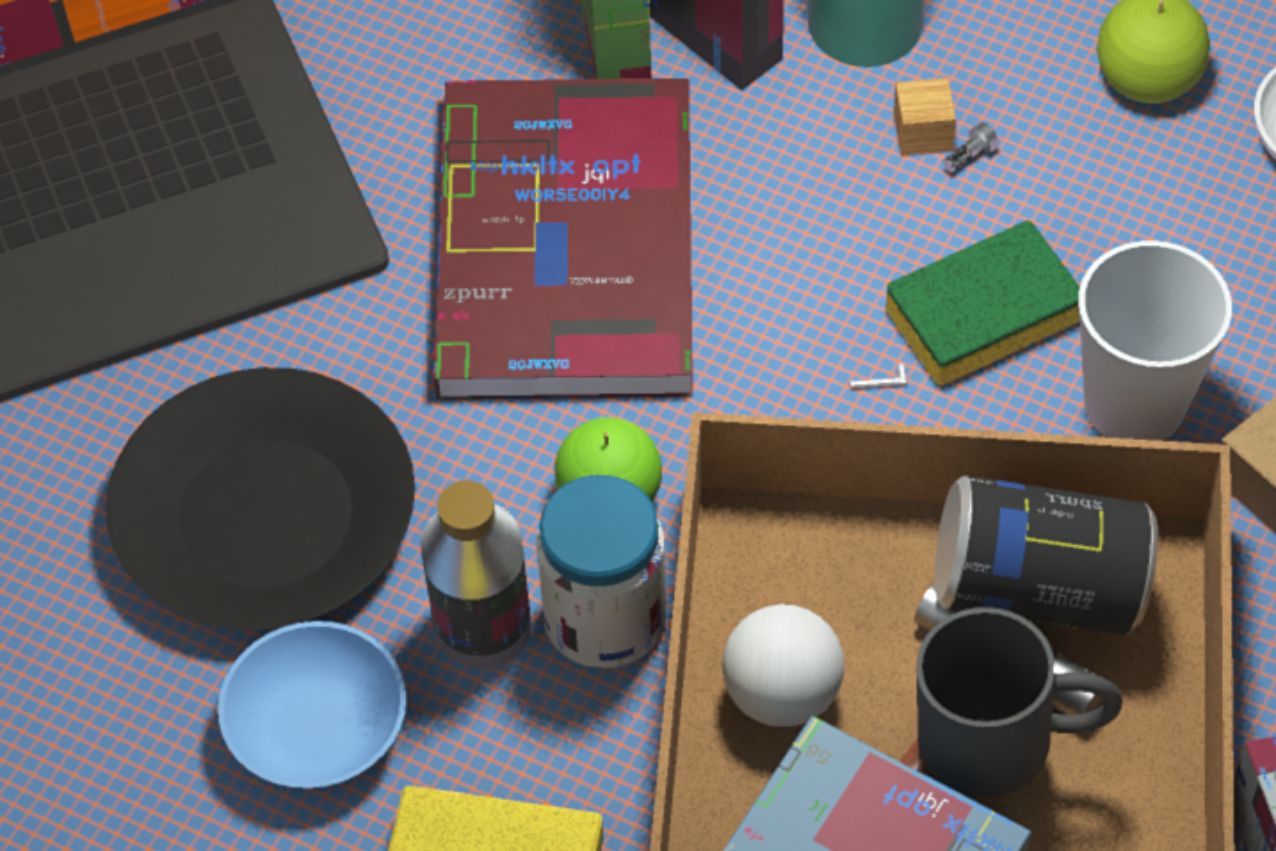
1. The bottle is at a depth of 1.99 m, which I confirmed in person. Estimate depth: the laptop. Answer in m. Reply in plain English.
The laptop has a depth from the camera of 2.3 m.
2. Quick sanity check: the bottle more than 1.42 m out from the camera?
yes
